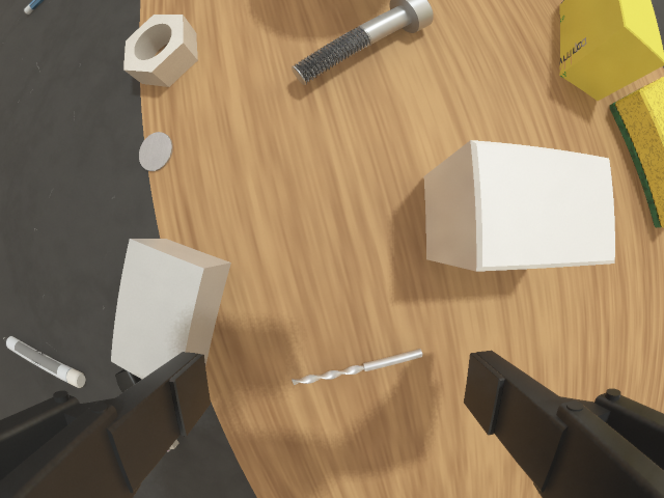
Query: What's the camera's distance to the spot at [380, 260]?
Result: 14.7 cm
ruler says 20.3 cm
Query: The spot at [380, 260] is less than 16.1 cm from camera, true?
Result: No
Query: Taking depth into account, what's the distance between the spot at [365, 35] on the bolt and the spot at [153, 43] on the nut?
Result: 17.1 cm
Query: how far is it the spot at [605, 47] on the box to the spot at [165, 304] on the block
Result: 34.1 cm
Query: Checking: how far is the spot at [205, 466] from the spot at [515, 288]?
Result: 28.6 cm
